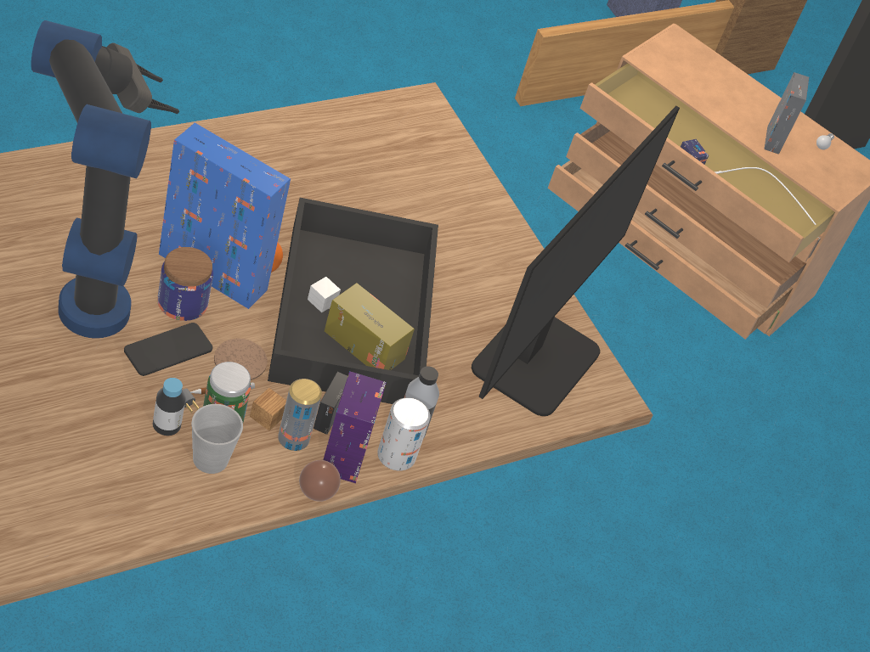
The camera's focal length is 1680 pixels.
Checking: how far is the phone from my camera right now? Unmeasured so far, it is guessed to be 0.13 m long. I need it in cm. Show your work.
Actual span ≈ 13.8 cm
Opposite edges: (131, 361), (205, 336)
Span in the image = √((205 - 131)² + (361 - 336)²) = 78 px
Distance from the camera = focal length × actual span / span in the image = 1680 × 13.8 / 78 = 297.2 cm
